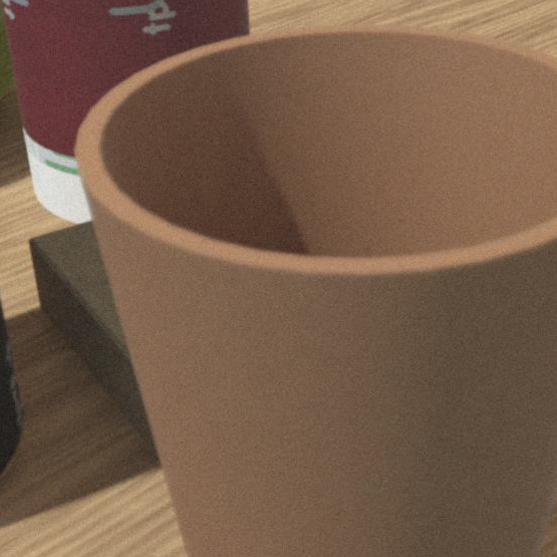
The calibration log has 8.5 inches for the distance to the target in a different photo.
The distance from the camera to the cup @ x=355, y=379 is 5.2 inches.
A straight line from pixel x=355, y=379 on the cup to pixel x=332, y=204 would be 2.5 inches long.
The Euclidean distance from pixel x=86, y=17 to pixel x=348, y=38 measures 5 inches.
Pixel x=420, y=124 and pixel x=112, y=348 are 3.6 inches apart.
